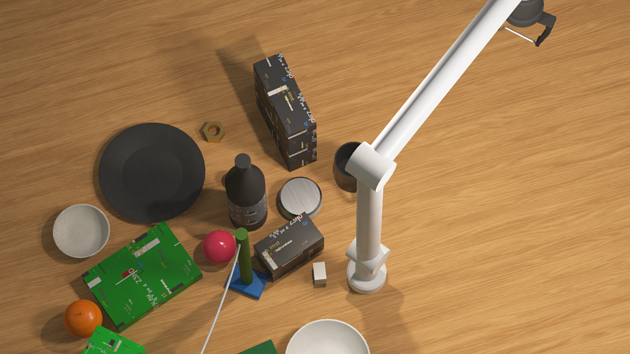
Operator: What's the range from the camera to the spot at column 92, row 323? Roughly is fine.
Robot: roughly 390 centimeters
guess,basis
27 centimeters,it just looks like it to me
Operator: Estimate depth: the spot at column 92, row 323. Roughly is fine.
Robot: roughly 390 centimeters
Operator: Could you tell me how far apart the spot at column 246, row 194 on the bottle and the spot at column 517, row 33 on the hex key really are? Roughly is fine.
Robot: roughly 59 centimeters
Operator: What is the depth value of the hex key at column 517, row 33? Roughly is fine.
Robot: roughly 382 centimeters
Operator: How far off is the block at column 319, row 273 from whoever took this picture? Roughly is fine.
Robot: roughly 397 centimeters
